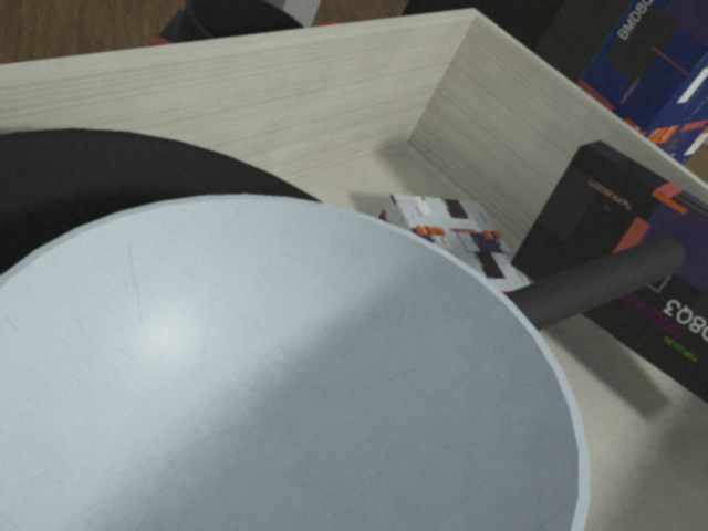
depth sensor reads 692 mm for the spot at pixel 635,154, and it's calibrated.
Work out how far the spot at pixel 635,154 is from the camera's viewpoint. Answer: It's 692 mm away.
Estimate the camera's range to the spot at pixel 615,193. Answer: The depth is 616 mm.
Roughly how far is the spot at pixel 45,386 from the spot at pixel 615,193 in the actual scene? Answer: It comes to 466 mm.
